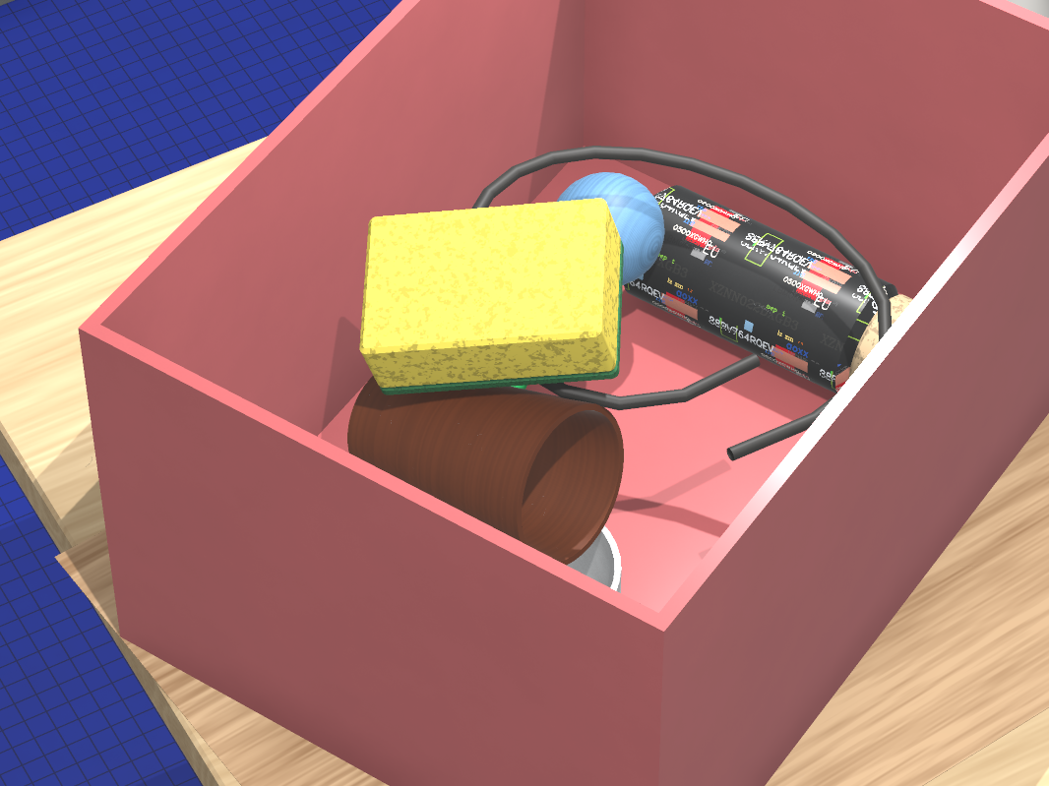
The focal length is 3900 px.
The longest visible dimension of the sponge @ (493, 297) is 0.12m.
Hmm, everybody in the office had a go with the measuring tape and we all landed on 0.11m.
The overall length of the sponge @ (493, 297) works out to 0.11m.
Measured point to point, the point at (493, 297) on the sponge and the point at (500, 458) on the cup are 0.07m apart.
